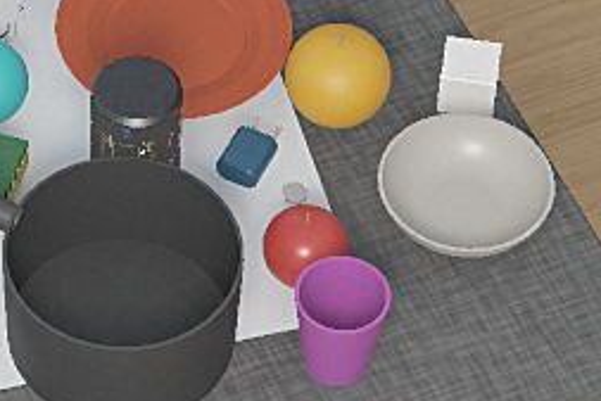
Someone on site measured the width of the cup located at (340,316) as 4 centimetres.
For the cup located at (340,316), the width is 4 centimetres.
